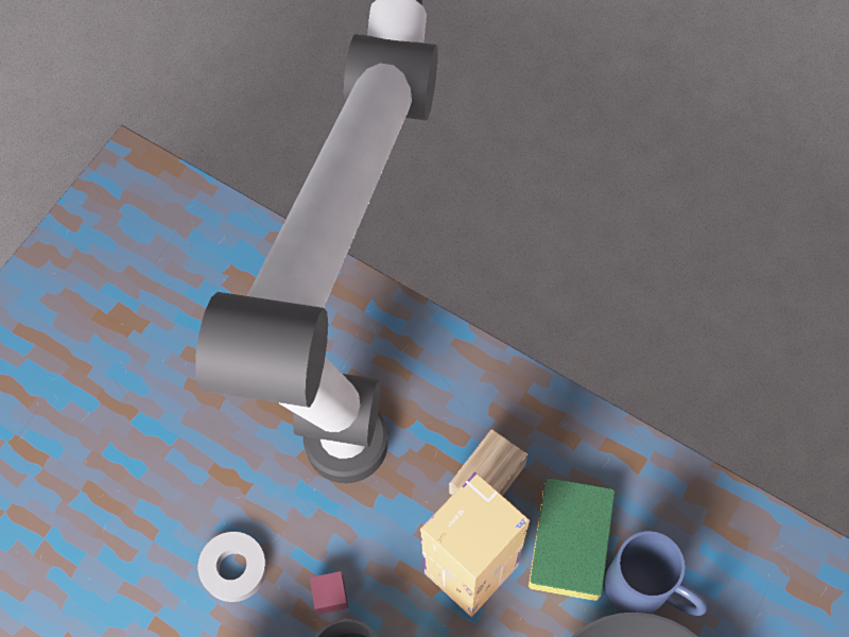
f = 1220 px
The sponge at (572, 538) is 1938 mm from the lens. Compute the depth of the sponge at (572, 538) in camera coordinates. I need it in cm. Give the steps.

Depth = 193.8 cm (your figure)
Answer: 193.8 cm
